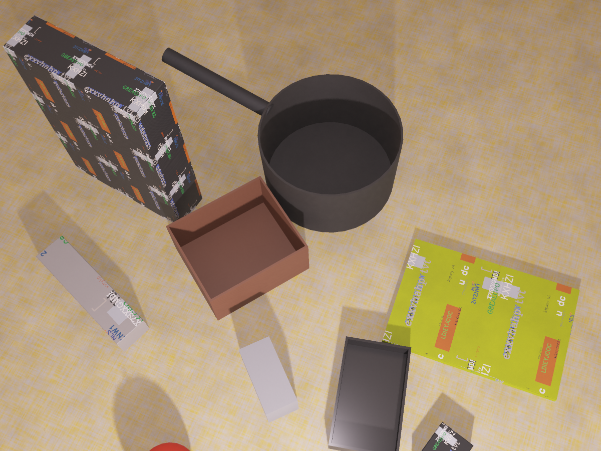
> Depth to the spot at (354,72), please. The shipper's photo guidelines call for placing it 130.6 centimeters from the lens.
Roughly 114.8 centimeters from the viewpoint.
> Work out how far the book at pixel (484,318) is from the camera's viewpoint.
That's 94.6 centimeters.
